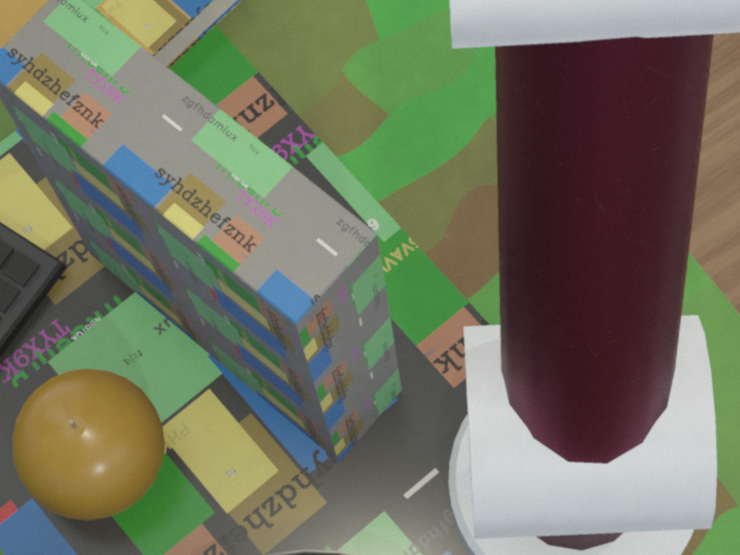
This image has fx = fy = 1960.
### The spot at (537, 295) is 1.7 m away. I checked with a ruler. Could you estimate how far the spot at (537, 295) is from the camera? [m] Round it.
1.7 m

